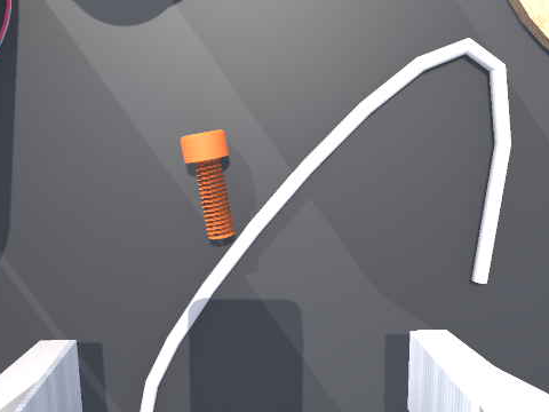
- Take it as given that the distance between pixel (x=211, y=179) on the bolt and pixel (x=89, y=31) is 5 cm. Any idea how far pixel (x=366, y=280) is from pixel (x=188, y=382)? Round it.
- approximately 6 cm
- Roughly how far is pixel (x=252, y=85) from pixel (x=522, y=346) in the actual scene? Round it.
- approximately 11 cm
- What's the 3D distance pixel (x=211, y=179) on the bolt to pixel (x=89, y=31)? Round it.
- 5 cm
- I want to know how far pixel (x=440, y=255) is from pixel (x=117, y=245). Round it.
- approximately 9 cm
